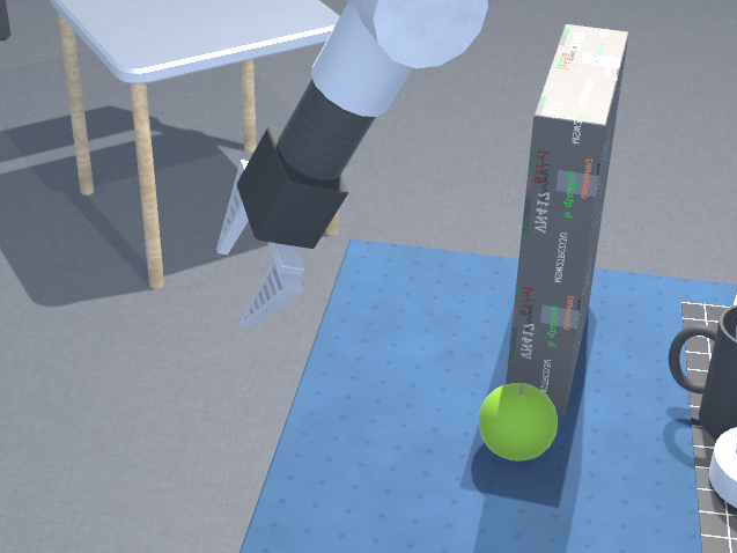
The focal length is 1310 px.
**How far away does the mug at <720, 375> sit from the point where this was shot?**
about 113.6 centimetres

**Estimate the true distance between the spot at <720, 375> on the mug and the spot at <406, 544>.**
about 31.4 centimetres

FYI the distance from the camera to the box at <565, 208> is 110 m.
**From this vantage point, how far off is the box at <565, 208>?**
It looks closer to 106.5 centimetres, so I'd double-check that 110 m.

